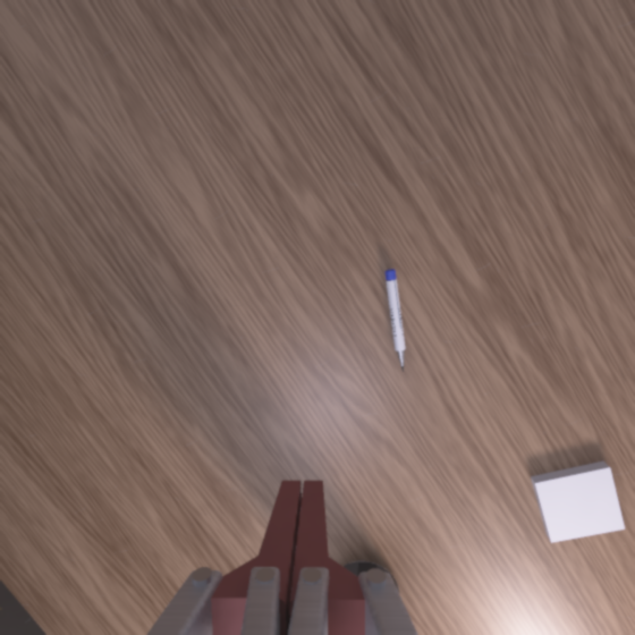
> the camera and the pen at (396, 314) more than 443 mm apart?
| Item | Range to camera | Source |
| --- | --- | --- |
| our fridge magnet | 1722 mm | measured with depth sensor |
No.
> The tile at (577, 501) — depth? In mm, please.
330 mm.
